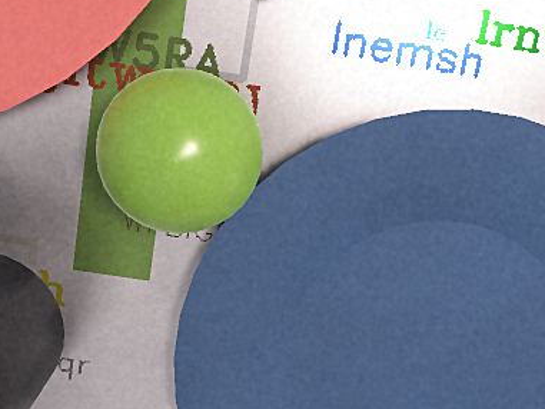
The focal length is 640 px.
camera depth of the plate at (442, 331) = 10 inches
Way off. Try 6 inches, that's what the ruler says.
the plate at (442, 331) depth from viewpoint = 6 inches
